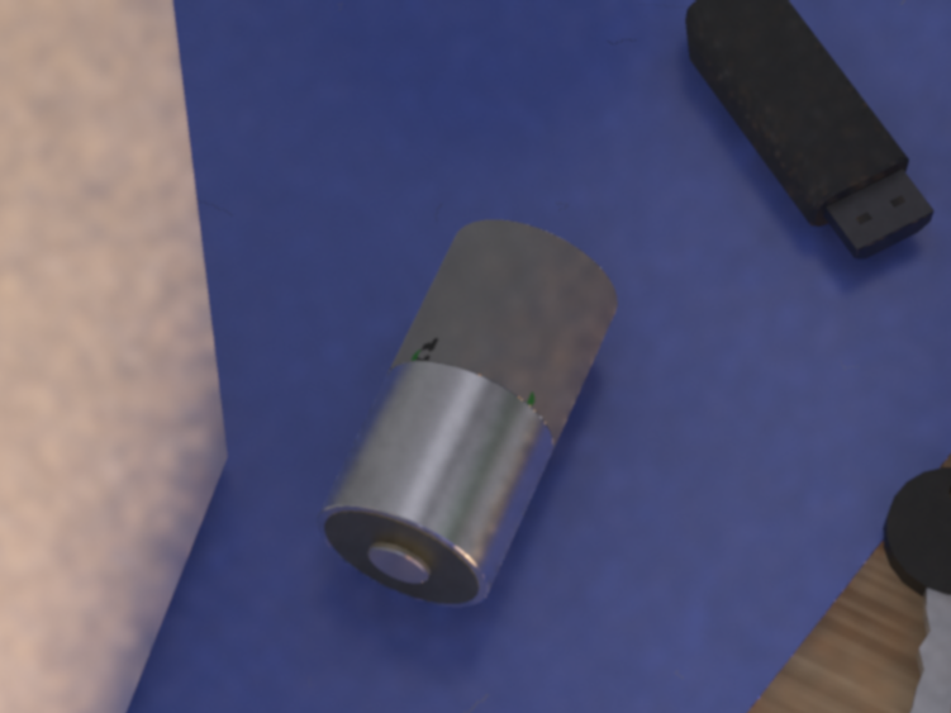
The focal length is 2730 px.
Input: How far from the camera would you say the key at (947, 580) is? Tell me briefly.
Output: Along the camera's viewing axis, the key at (947, 580) is 388 millimeters out.
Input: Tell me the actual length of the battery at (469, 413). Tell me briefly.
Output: Along its longest axis, the battery at (469, 413) measures 55 millimeters.
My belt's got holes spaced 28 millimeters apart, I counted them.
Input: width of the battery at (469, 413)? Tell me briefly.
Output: In reality, the battery at (469, 413) is 25 millimeters wide.
